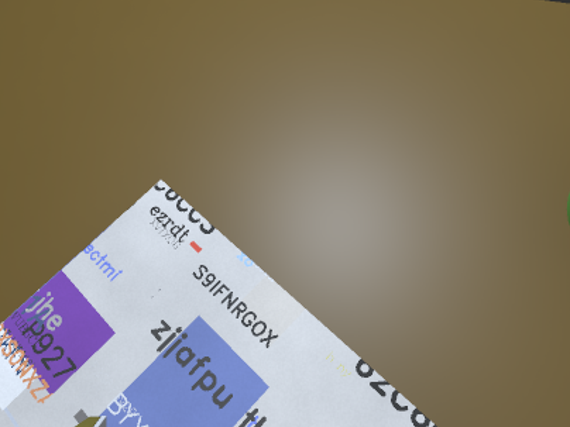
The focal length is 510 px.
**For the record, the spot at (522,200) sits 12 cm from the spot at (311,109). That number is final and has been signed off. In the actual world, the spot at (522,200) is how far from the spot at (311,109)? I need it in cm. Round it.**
12

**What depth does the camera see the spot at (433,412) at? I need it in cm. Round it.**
21

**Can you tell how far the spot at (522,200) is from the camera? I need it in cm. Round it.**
25

